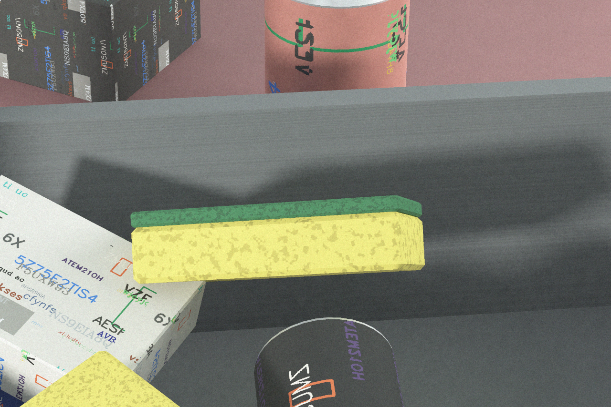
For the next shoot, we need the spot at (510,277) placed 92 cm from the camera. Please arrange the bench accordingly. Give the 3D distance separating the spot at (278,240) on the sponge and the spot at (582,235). ~19.8 cm
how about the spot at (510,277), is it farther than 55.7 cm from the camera yes
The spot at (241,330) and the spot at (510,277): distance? I'd say 12.6 cm.
